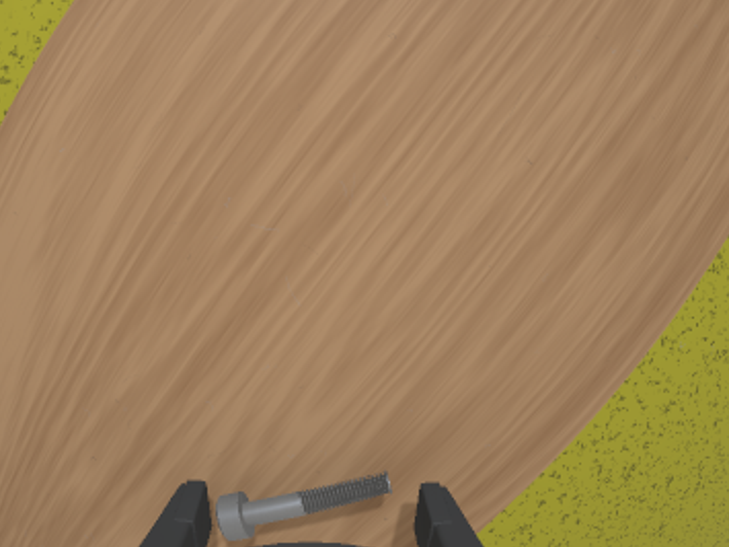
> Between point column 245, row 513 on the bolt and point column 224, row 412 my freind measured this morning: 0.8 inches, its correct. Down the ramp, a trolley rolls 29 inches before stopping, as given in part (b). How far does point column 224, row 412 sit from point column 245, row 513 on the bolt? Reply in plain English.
It comes to 0.8 inches.
